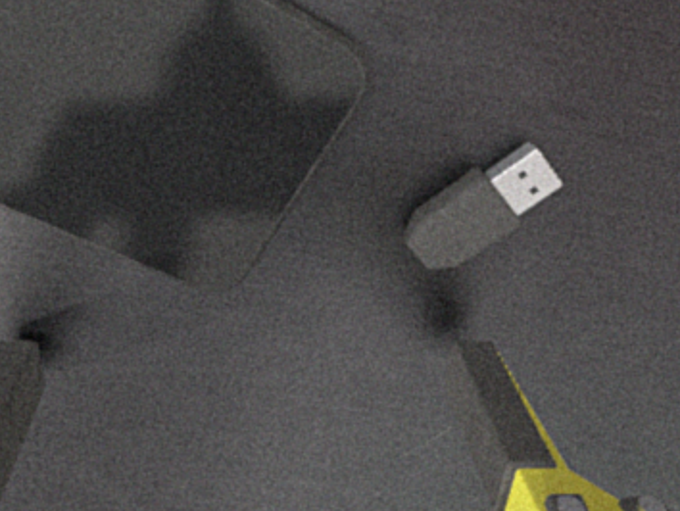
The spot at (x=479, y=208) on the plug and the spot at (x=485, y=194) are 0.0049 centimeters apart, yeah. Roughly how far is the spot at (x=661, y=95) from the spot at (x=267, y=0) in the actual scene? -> 9.1 centimeters
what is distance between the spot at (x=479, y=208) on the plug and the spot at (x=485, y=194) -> Roughly 0.3 centimeters. The 0.0049 centimeters figure must have the wrong number or unit.
